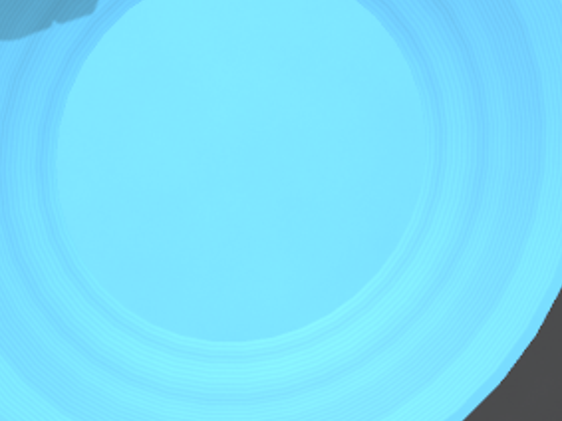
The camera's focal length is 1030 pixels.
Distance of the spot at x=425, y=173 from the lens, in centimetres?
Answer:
24 cm
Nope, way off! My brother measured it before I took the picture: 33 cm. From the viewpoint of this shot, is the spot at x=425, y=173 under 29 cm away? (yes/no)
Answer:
No
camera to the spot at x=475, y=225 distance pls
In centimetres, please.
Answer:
33 cm
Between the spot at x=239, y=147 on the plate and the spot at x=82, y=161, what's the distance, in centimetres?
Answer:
5 cm
